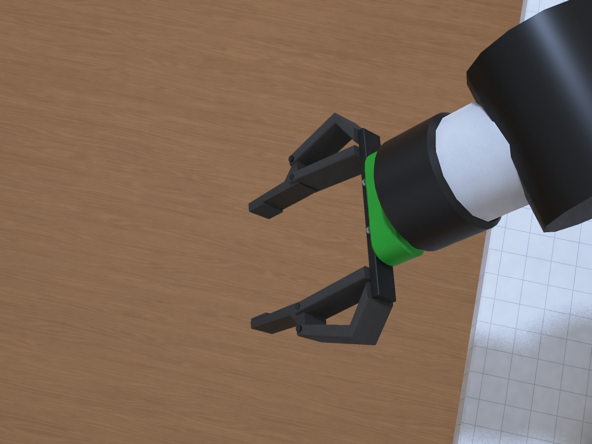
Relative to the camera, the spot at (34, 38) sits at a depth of 1657 millimetres.
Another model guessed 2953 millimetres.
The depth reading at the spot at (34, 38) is 1657 millimetres.
